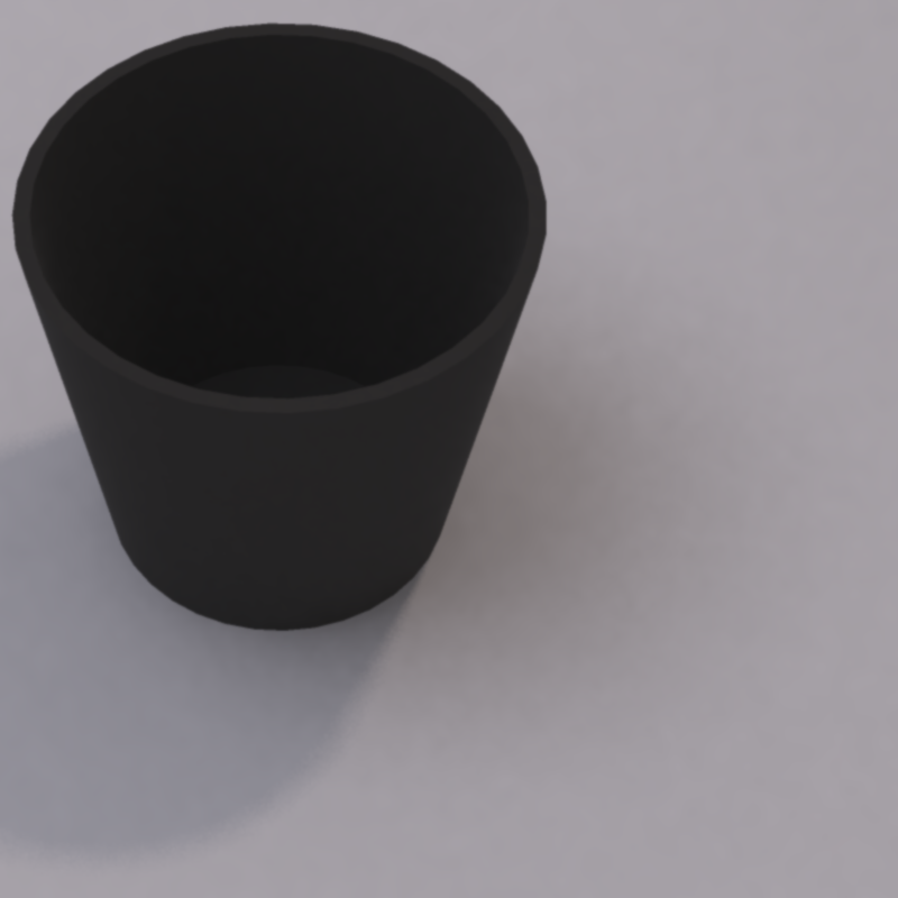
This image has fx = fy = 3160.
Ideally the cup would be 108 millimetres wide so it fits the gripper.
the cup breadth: 85 millimetres.
